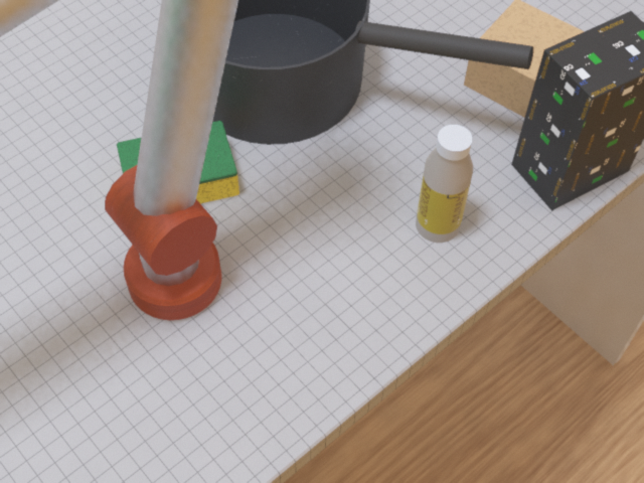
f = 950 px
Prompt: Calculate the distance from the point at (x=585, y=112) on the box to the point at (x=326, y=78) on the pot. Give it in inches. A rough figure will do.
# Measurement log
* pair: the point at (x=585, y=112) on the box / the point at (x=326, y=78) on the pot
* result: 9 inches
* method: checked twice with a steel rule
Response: 9 inches

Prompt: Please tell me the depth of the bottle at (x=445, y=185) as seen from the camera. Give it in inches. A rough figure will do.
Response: 30 inches

